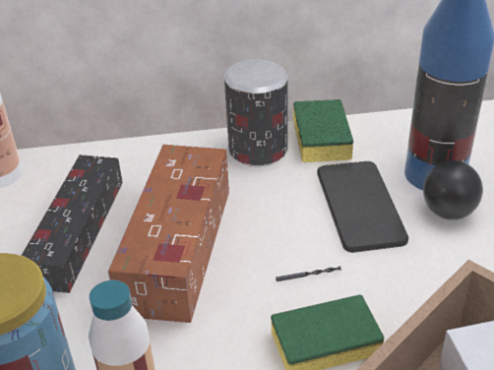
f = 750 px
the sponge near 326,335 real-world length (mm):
97
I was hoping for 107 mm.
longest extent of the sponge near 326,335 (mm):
97
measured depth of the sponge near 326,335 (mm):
694
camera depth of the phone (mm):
859
